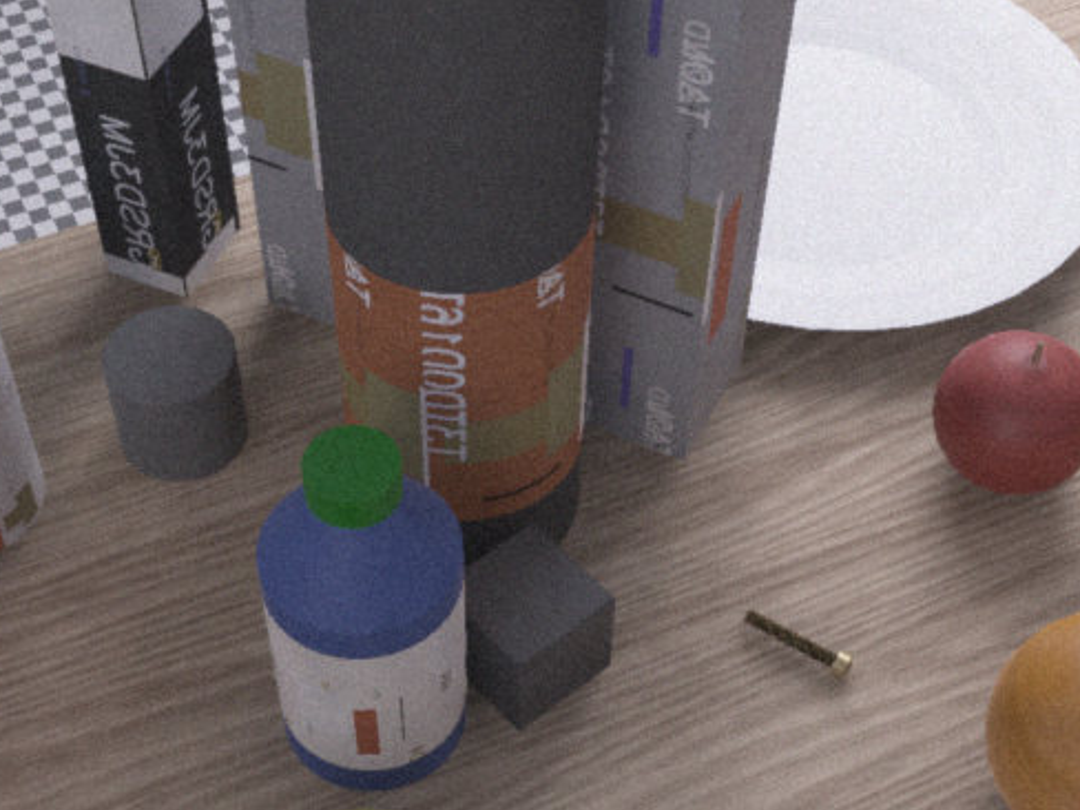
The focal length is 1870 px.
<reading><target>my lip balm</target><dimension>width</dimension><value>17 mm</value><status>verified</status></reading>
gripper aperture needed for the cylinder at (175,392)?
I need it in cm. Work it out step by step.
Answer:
Distance from the camera ≈ 70.9 cm
Edges: (114, 409), (239, 378)
Span in pixels = √((239 - 114)² + (409 - 378)²) = 129 px
True span = distance from the camera · span in pixels / focal length = 70.9 · 129 / 1870 = 4.9 cm
